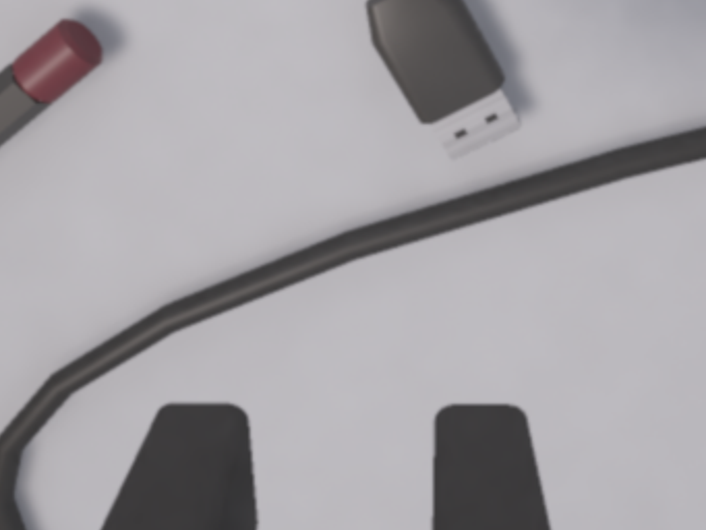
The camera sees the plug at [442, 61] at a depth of 8 inches.
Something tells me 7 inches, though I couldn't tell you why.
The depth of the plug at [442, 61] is 8 inches.
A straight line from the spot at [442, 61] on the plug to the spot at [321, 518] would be 5 inches long.
